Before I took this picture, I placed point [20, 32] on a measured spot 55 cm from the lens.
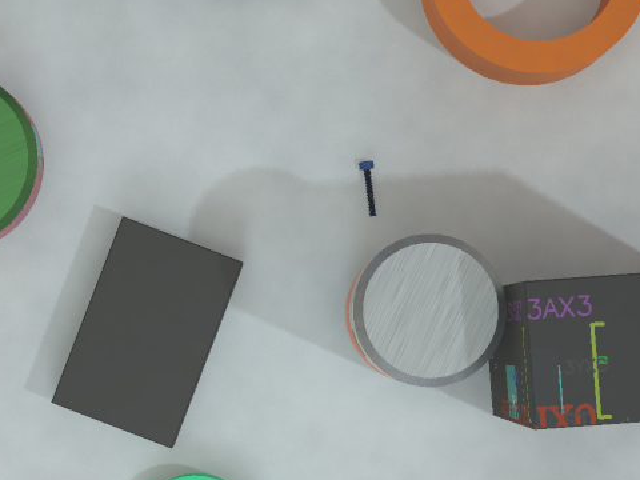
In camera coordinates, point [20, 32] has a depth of 55 cm.
